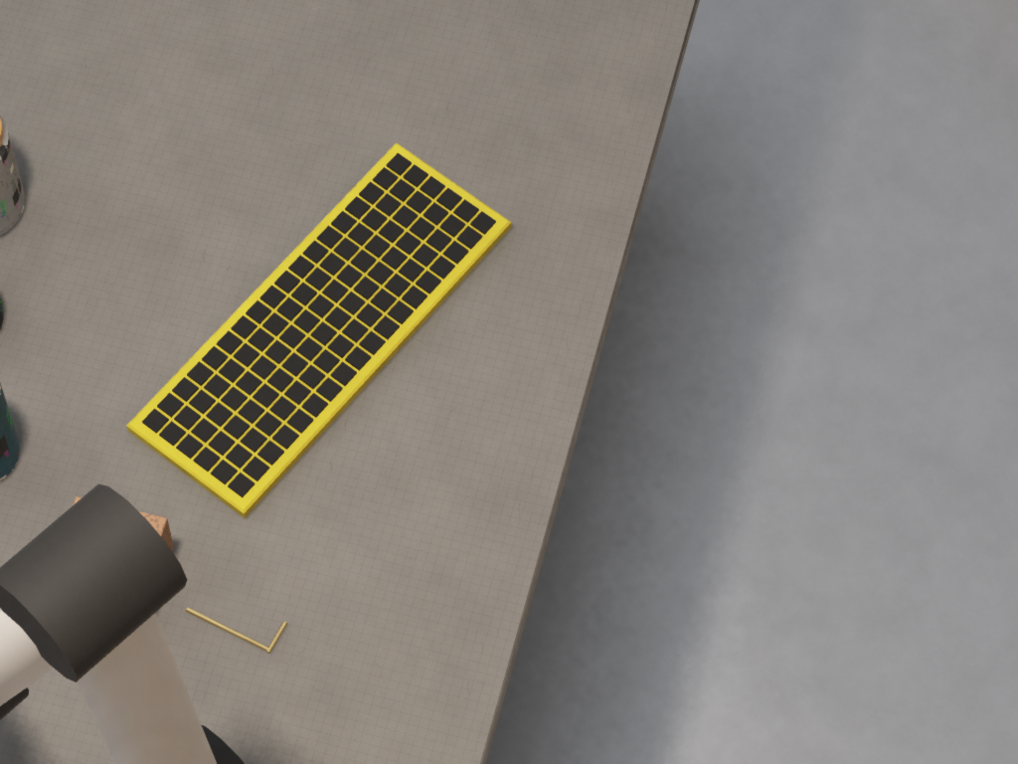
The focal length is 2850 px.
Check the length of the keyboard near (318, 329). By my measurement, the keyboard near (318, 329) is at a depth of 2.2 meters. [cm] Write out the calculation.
Distance: about 220.0 cm, as given
Opposite edges: (184, 473), (452, 181)
Apparent size = sqrt((452 - 184)^2 + (473 - 181)^2) = 396 px
Actual size = distance * apparent size / focal length = 220.0 * 396 / 2850 = 30.6 cm
